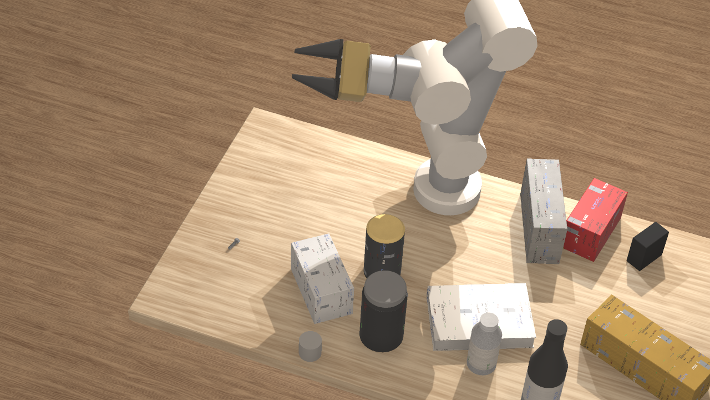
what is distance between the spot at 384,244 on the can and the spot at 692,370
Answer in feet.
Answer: roughly 1.8 ft
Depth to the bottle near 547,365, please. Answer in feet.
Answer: roughly 6.8 ft
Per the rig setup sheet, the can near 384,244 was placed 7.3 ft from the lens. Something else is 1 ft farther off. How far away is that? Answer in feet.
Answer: 8.3 ft
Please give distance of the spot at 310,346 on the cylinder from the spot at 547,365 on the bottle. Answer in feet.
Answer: roughly 1.3 ft
